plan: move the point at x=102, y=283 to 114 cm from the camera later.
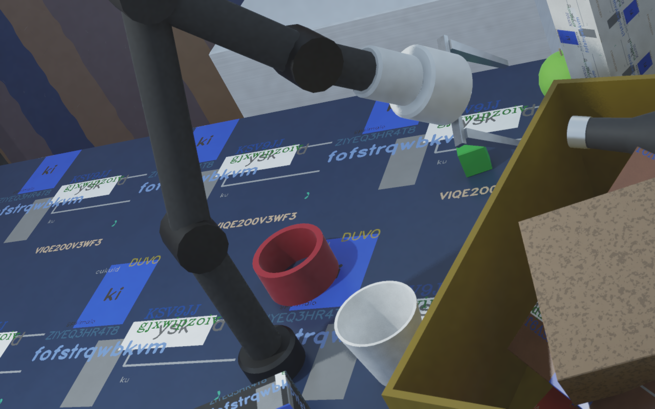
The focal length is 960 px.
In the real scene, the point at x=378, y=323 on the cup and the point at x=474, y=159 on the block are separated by 28 cm, point to point.
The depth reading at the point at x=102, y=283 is 134 cm.
